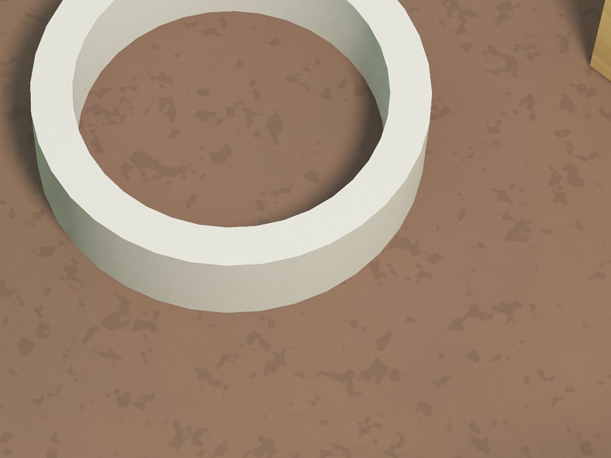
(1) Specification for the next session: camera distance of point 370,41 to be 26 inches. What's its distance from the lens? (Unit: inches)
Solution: 24.8 inches
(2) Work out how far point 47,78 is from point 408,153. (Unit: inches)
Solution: 3.5 inches
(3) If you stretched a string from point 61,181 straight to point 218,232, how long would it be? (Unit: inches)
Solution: 1.5 inches
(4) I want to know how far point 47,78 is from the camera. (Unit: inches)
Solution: 24.3 inches
